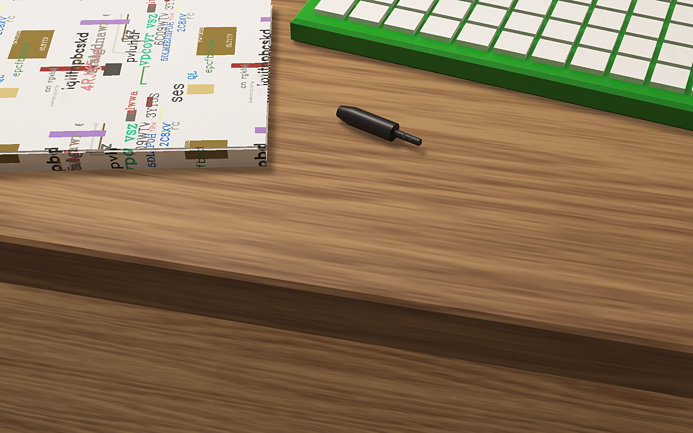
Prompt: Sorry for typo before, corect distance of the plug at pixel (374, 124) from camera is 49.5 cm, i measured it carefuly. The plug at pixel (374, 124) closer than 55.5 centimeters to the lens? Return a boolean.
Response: True

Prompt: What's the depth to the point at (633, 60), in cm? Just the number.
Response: 51.6

